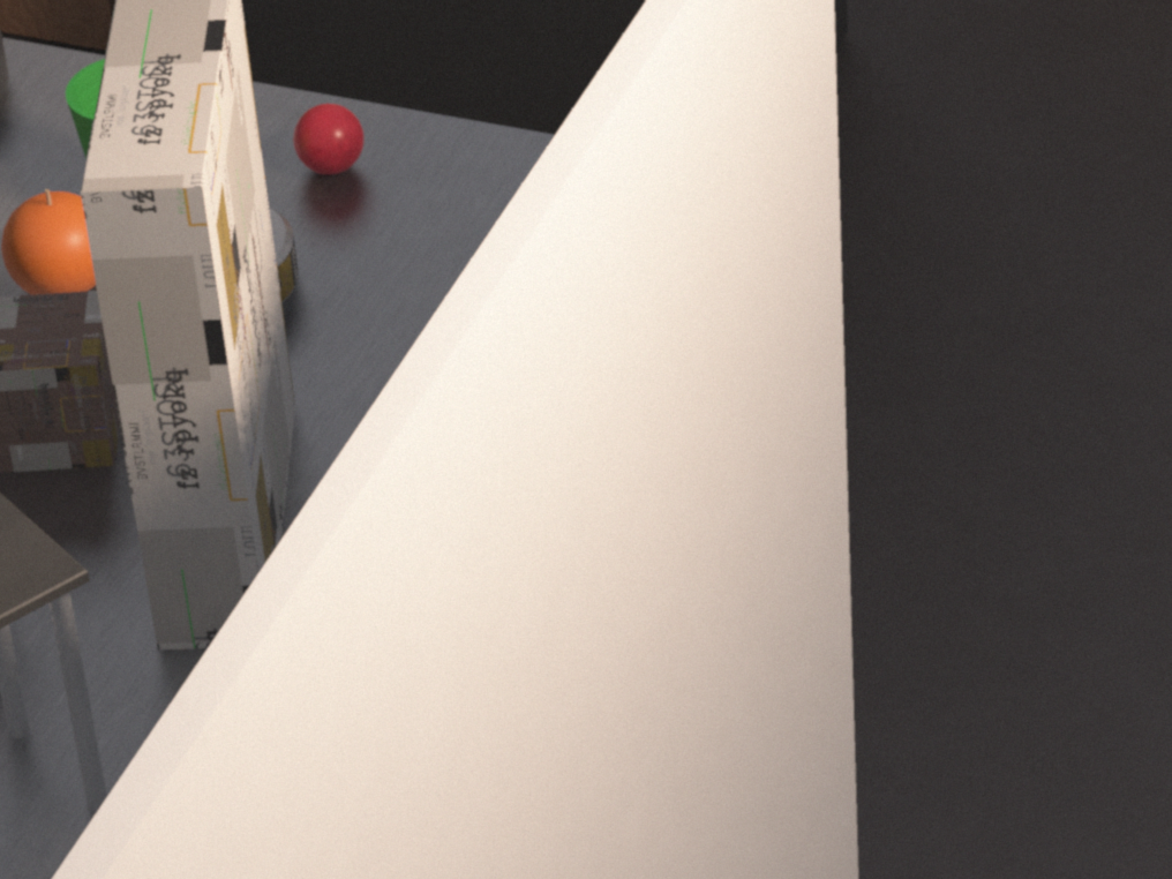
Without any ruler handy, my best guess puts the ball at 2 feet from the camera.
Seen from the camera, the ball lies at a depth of 8 feet.
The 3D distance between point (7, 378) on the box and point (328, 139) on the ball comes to 1 foot.
